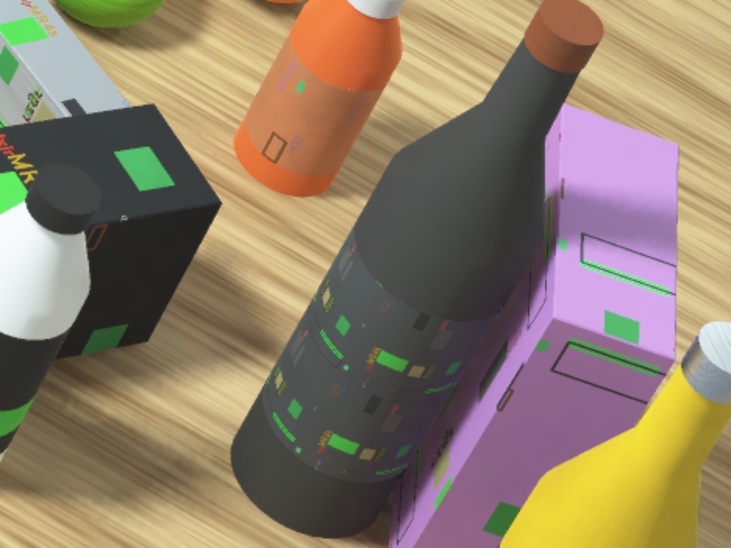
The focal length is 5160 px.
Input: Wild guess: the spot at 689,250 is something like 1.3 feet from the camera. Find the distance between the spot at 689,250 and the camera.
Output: 8.6 feet.
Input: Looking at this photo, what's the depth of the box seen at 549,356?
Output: 7.4 feet.
